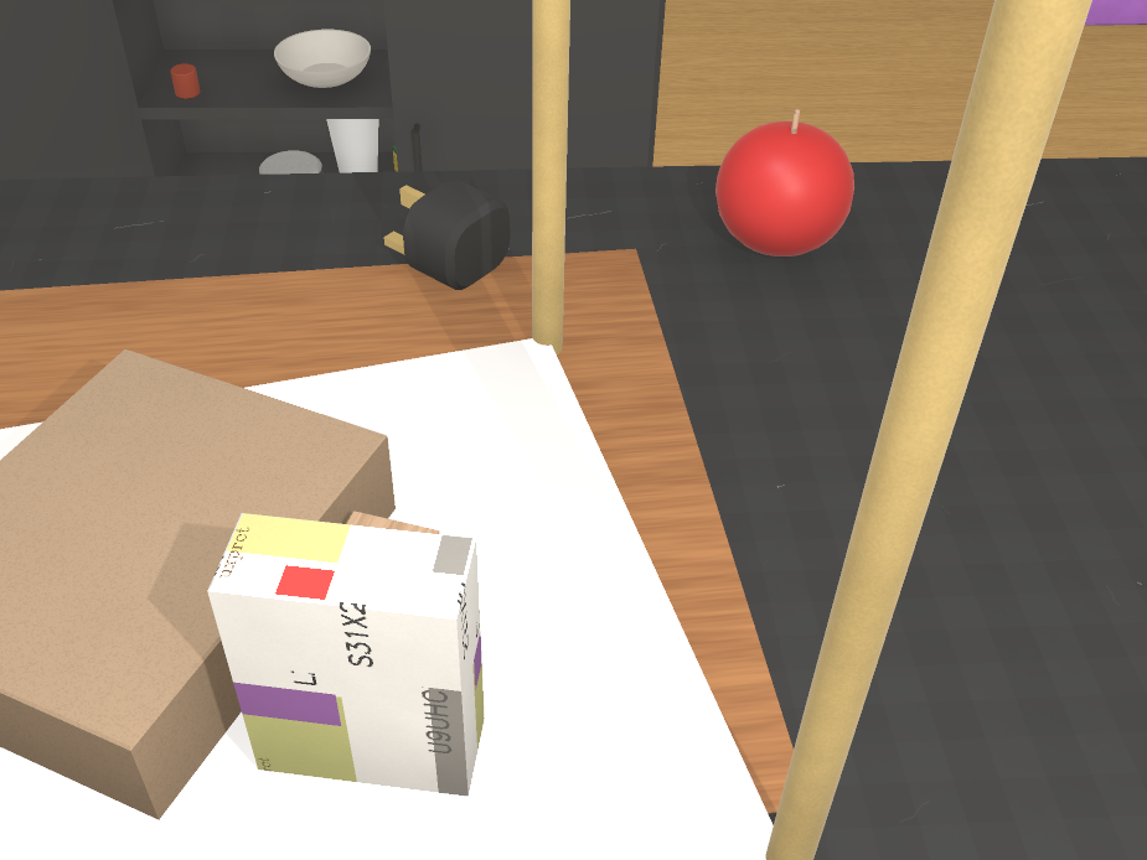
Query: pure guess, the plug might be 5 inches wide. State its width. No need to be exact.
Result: About 2 inches across.
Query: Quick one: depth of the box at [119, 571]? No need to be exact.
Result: Close to 14 inches.
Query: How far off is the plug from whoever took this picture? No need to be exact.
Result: Roughly 20 inches from the viewpoint.
